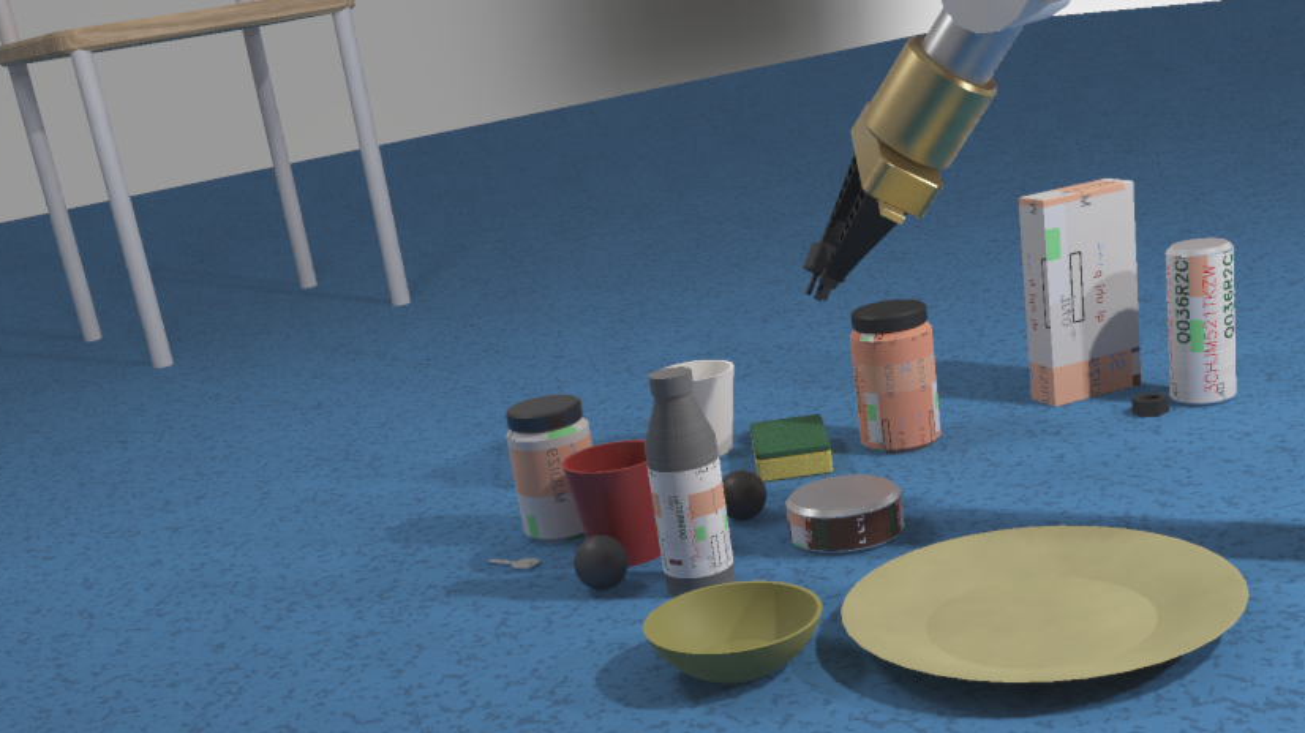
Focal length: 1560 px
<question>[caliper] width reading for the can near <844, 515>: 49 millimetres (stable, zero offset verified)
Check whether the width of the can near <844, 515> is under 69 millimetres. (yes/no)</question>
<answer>yes</answer>
